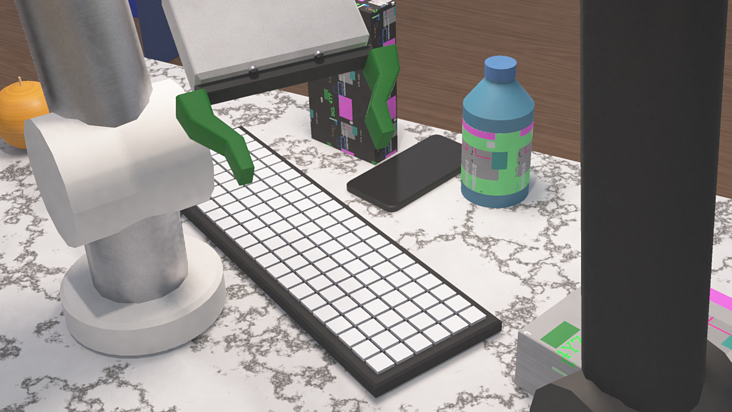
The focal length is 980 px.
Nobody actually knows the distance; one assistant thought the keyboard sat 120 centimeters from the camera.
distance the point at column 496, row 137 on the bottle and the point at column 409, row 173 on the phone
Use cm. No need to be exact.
about 12 centimeters
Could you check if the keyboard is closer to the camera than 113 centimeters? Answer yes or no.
yes
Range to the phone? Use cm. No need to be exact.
about 102 centimeters
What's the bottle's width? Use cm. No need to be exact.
about 7 centimeters
